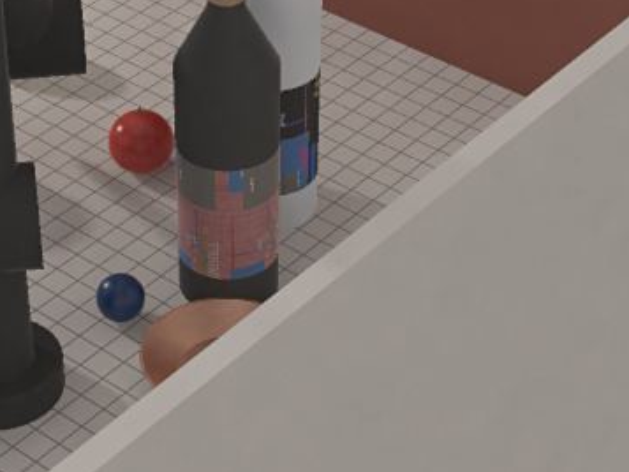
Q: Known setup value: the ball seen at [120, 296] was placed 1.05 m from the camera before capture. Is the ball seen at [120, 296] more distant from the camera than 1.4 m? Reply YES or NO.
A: NO
